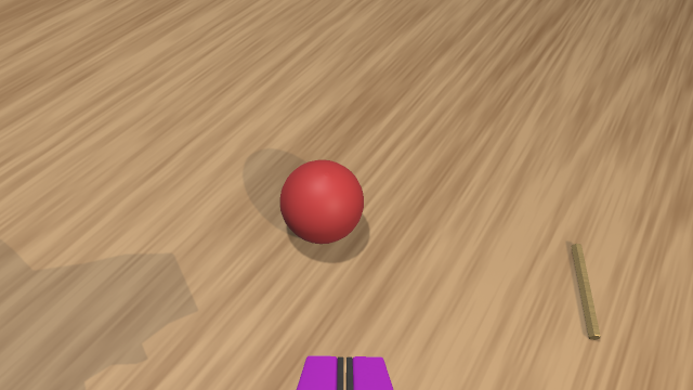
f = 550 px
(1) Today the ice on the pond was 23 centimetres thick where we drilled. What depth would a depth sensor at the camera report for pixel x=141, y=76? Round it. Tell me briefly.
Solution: The z-distance from the camera to pixel x=141, y=76 is 33 centimetres.
